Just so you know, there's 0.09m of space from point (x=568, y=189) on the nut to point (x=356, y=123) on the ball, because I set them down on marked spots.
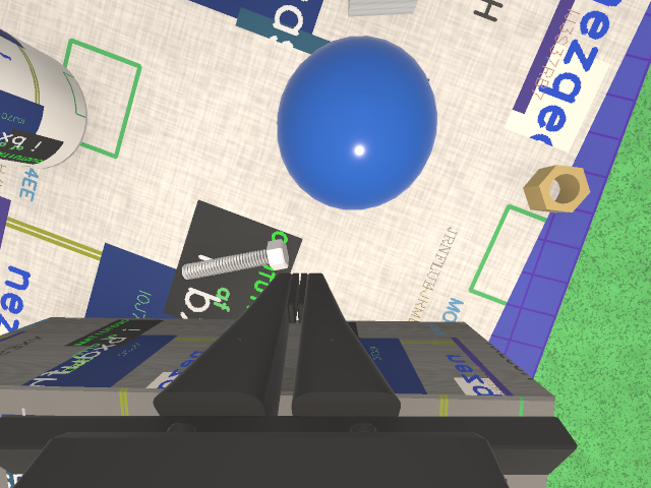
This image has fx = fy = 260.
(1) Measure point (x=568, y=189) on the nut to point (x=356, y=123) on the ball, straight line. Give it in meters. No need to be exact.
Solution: 0.09m
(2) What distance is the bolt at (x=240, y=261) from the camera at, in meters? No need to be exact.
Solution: 0.1m
